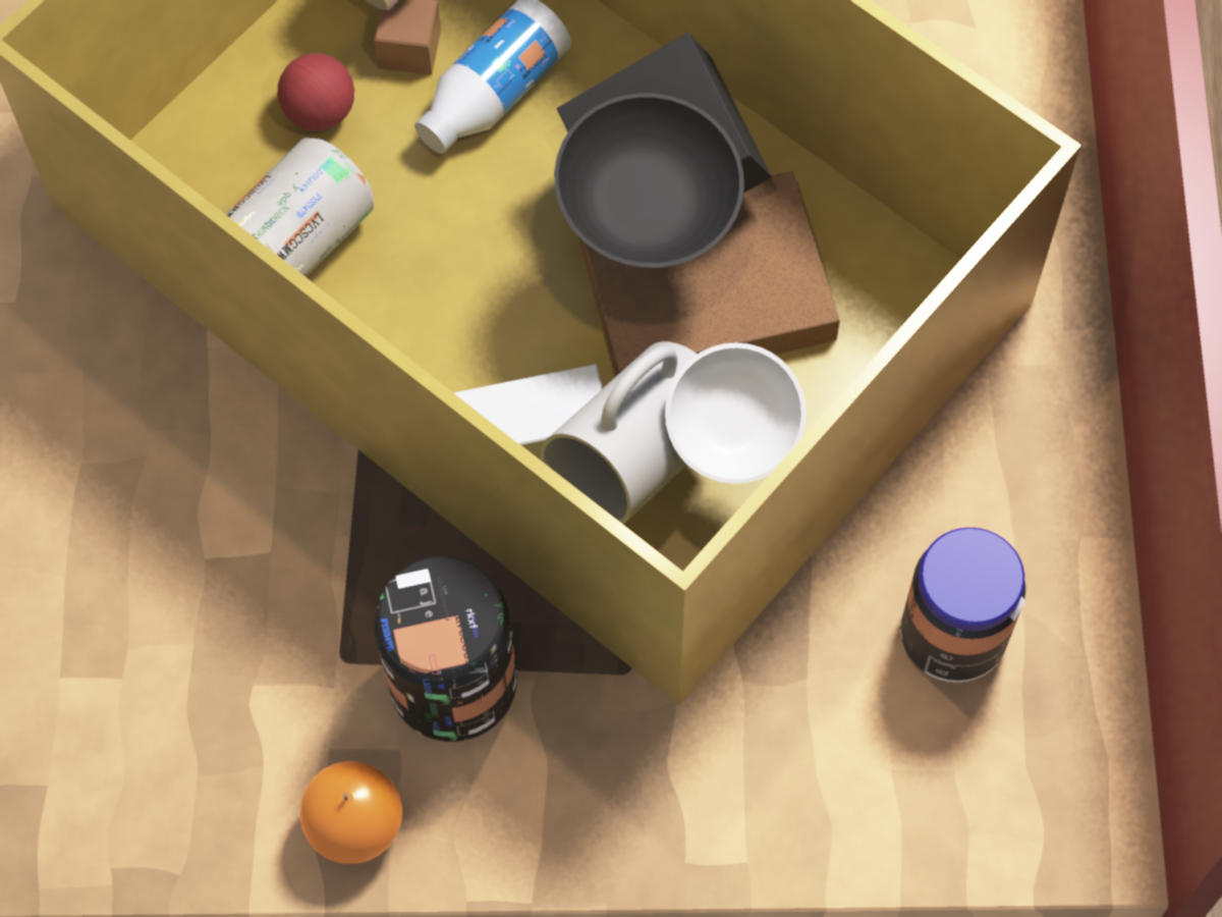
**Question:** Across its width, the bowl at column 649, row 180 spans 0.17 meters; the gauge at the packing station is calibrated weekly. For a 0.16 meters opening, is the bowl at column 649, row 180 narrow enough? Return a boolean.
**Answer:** False

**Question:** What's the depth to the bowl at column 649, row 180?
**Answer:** About 2.44 meters

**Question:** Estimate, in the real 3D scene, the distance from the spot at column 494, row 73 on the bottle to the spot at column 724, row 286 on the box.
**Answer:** About 0.32 meters

